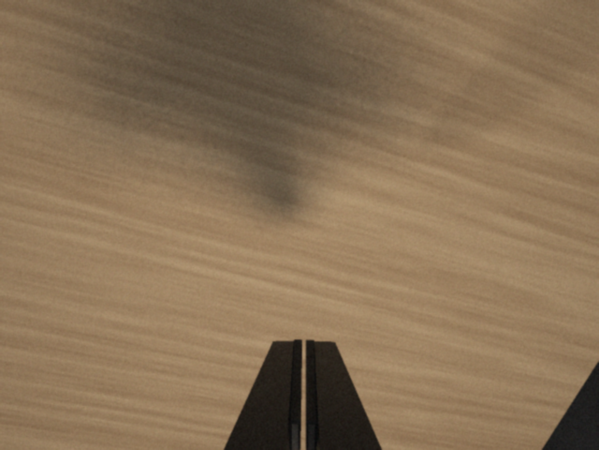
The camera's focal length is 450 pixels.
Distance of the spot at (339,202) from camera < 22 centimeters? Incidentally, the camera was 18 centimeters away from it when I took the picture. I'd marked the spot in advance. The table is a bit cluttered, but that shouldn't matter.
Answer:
yes
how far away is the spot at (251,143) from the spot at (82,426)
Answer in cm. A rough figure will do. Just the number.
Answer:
15
